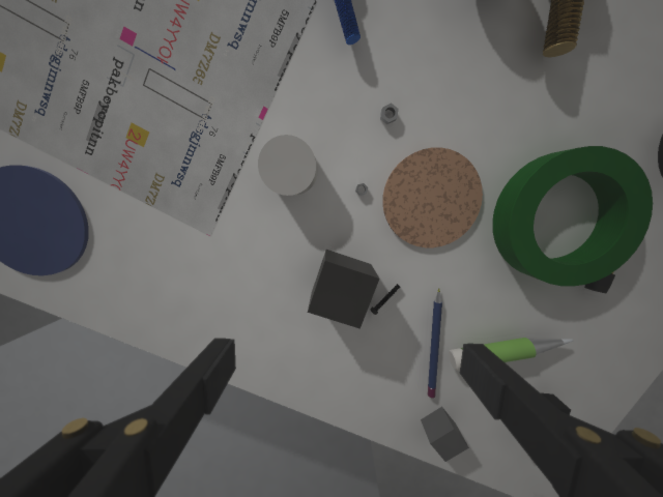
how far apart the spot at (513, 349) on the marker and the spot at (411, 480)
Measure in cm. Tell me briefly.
Looks like 142.1 cm.
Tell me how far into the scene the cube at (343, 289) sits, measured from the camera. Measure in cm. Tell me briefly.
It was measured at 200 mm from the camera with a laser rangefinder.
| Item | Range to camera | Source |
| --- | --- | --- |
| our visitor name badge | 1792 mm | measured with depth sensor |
No need to estimate: it's 20 cm.
